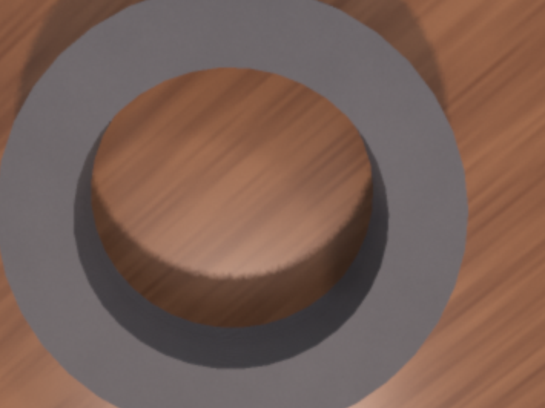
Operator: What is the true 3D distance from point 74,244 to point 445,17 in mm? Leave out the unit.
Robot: 110
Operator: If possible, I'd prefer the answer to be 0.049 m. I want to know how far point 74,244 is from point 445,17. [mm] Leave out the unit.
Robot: 110
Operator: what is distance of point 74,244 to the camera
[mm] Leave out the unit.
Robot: 198
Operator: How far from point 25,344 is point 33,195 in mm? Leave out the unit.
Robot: 57
